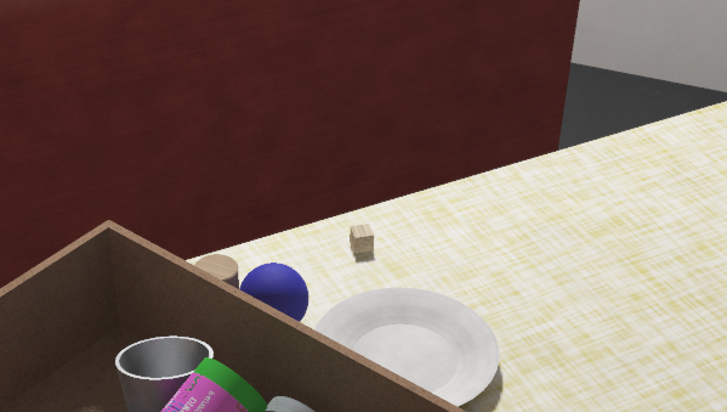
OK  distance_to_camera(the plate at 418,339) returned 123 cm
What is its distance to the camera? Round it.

123 cm

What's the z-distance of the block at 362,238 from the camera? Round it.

133 cm

